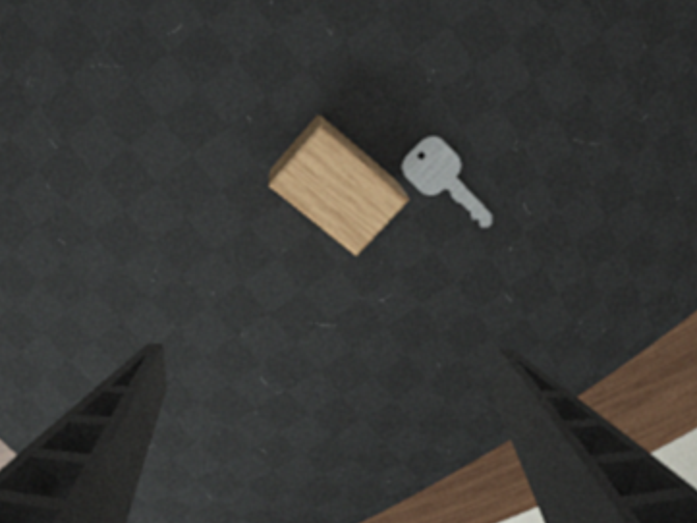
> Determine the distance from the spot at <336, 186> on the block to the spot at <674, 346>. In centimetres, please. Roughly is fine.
25
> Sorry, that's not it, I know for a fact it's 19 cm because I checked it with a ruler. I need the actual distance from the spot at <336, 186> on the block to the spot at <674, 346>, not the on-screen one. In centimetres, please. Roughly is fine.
19
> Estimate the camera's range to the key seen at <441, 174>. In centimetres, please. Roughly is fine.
21
